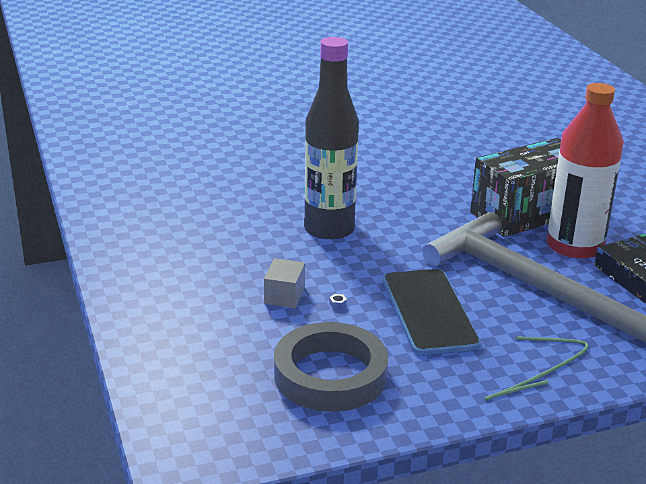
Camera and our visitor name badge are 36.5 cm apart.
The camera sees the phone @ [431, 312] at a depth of 112.1 cm.
